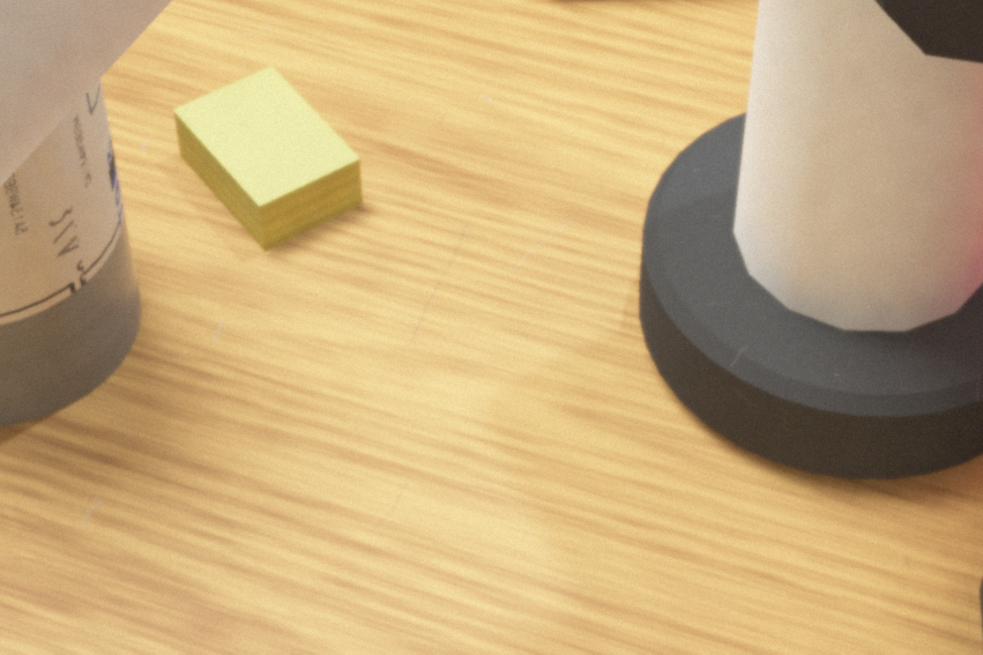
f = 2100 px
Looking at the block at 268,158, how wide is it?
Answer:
3.8 centimeters
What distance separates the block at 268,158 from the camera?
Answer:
61.6 centimeters
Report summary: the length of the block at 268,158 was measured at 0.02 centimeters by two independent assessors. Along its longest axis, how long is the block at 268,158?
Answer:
0.02 centimeters can't be right. It looks like about 5.4 centimeters.
